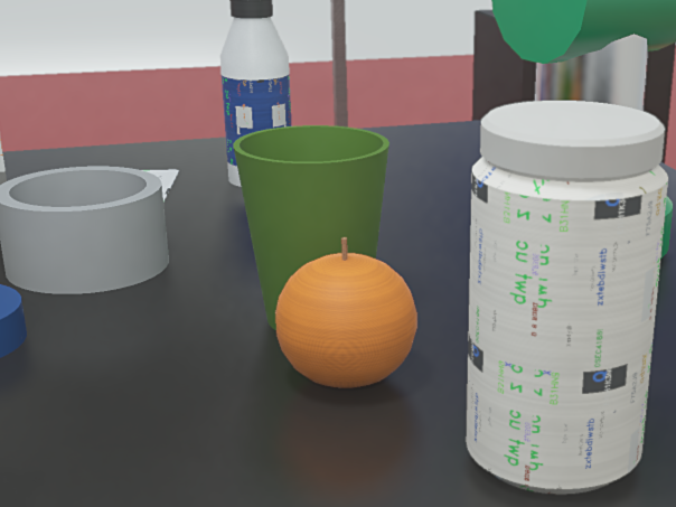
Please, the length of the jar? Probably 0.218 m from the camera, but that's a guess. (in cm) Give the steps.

Distance: about 42.2 cm
Endpoints: (550, 493), (574, 101)
Apparent size = sqrt((574 - 550)^2 + (493 - 101)^2) = 393 px
Focal length: about 1100 px
True size = distance * apparent size / focal length = 42.2 * 393 / 1100 = 15.1 cm
